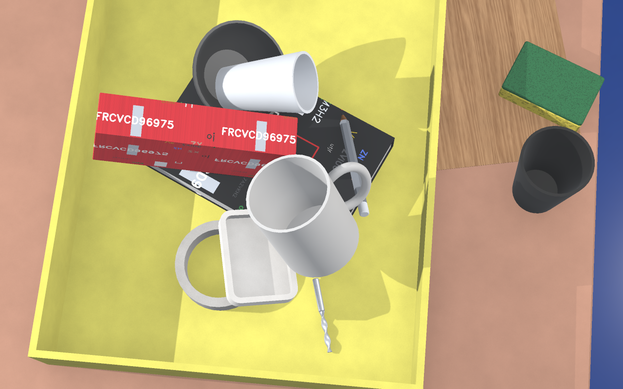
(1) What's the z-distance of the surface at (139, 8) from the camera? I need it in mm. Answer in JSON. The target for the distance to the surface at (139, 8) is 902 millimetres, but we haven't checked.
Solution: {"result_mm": 1186}
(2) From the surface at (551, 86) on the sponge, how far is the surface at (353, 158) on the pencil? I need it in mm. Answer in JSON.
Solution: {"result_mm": 246}
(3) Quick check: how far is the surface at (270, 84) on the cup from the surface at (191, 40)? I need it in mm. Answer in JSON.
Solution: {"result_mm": 185}
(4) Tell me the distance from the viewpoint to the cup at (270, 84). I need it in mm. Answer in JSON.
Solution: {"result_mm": 1034}
